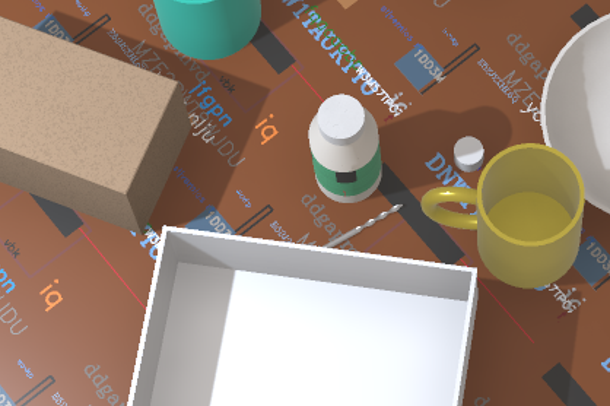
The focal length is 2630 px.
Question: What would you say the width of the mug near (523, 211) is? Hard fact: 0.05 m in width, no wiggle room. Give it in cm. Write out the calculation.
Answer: Physical span = 5.0 cm (given)
No estimate is needed, so the answer is 5.0 cm.
